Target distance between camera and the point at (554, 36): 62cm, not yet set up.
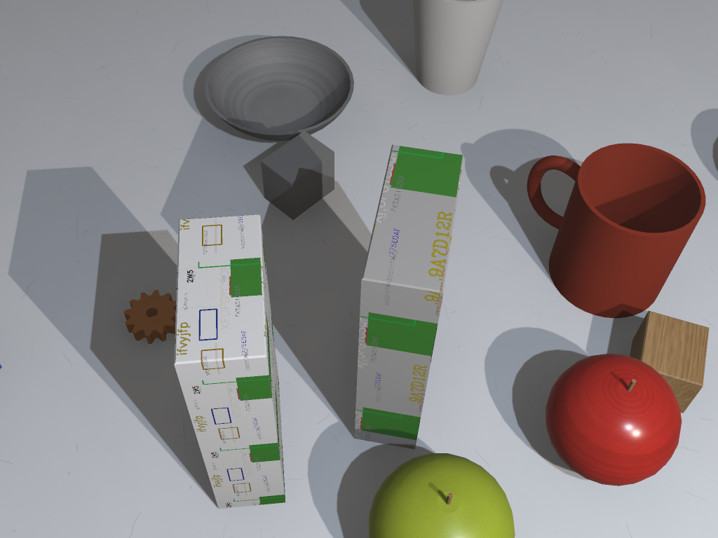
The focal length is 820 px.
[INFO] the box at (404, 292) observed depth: 39.3cm
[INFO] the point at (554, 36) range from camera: 78.5cm
